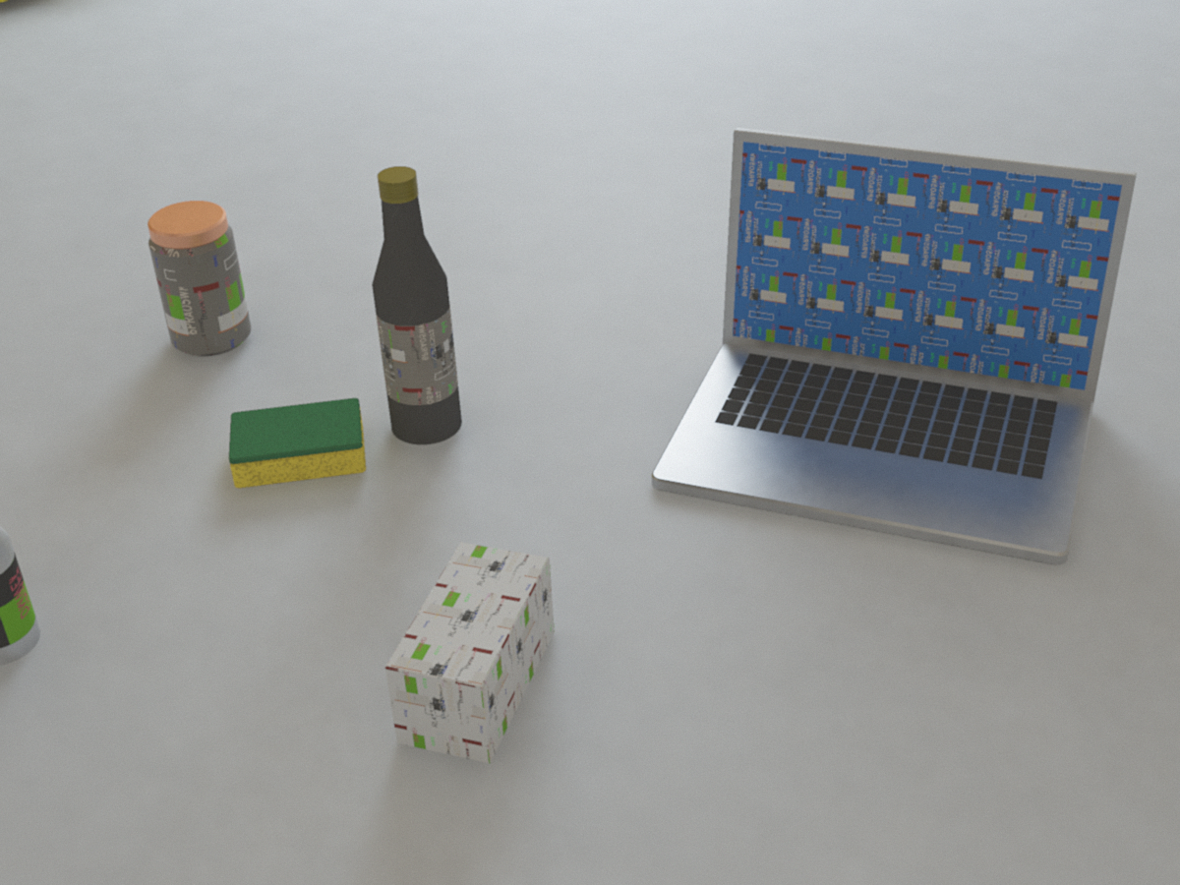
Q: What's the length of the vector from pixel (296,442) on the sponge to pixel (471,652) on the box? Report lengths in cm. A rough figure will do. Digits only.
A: 33
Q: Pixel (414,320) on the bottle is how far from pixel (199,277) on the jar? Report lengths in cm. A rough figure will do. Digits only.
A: 26
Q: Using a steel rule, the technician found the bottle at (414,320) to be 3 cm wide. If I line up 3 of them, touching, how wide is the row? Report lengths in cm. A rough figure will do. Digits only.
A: 9
